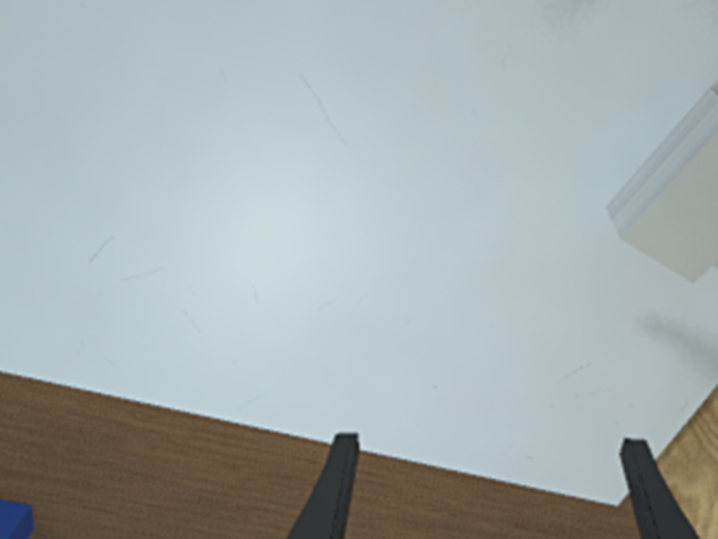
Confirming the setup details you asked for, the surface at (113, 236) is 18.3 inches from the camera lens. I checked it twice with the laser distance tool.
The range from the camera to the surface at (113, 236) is 18.3 inches.
